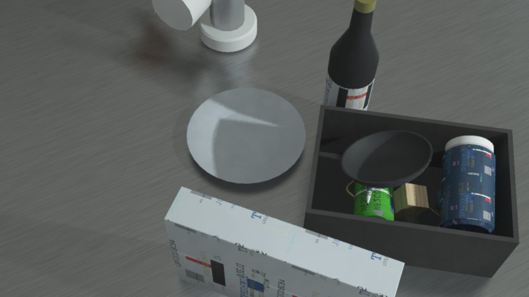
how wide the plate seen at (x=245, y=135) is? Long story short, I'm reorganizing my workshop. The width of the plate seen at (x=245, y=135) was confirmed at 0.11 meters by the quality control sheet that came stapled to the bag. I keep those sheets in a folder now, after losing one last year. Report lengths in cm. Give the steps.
Physical size: about 11.0 cm (as stated)
So the width is 11.0 cm.
